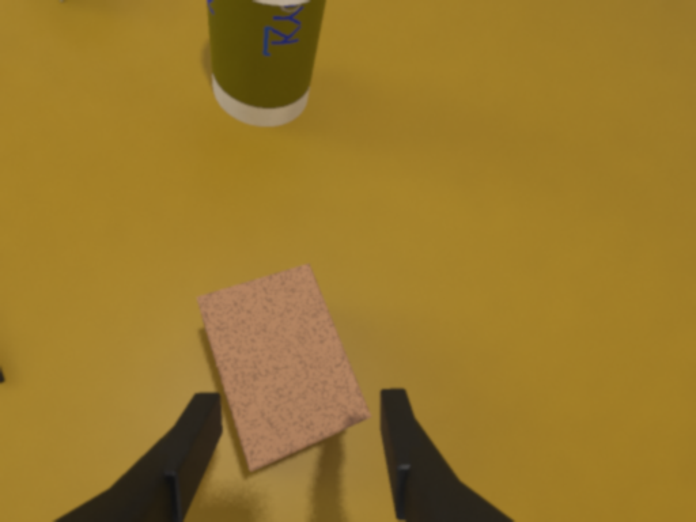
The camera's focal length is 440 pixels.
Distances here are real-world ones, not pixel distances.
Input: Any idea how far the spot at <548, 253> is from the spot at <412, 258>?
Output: My estimate is 8.8cm.
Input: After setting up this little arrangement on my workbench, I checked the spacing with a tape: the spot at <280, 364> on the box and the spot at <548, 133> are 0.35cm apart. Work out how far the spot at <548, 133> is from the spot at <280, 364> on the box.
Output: That 0.35cm doesn't fit this picture. I'd estimate 25.5cm.
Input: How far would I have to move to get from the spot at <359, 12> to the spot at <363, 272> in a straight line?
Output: Somewhere around 20cm.
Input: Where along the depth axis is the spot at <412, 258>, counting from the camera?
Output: I'd estimate 24.4cm.
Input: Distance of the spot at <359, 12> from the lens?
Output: Maybe 31.5cm.
